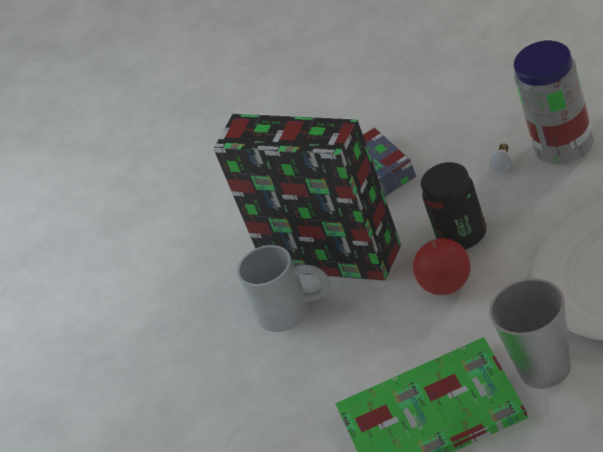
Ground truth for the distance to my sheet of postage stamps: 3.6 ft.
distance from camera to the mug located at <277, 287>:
7.6 ft.
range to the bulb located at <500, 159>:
7.9 ft.
